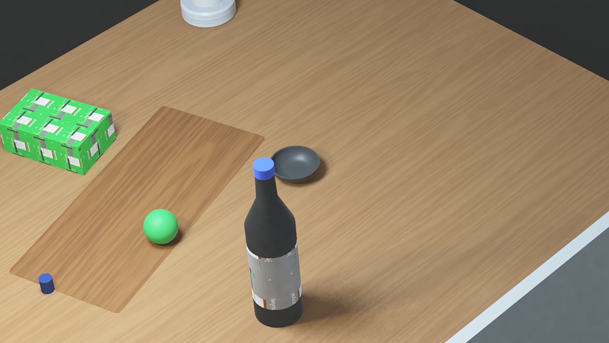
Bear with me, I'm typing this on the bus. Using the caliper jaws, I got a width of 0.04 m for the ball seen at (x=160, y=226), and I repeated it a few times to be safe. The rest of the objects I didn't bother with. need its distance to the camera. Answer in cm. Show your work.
Real size ≈ 4.0 cm (as stated)
Edge pixels: (148, 238), (172, 214)
Apparent size = √((172 - 148)² + (238 - 214)²) = 34 px
Focal length ≈ 1550 px
Distance from the camera = focal length × real size / apparent size = 1550 × 4.0 / 34 = 182.4 cm
